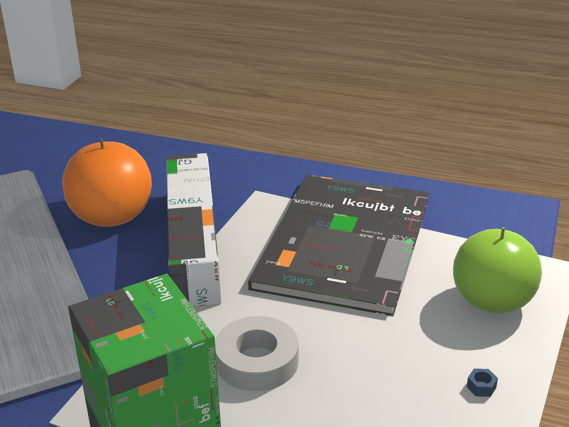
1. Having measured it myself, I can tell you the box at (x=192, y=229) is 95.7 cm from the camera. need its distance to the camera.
95.7 cm.
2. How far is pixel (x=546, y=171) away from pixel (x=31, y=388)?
Around 263.8 cm.
